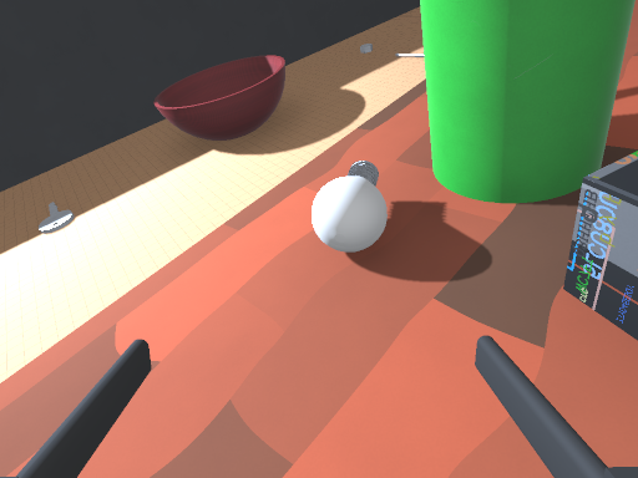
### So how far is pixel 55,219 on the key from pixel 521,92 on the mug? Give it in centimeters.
32.7 centimeters.

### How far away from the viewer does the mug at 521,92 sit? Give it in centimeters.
17.2 centimeters.

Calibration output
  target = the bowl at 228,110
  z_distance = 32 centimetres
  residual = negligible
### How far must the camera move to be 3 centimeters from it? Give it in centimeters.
29 centimeters.

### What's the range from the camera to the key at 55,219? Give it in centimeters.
31.5 centimeters.

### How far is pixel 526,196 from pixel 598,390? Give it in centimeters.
10.2 centimeters.

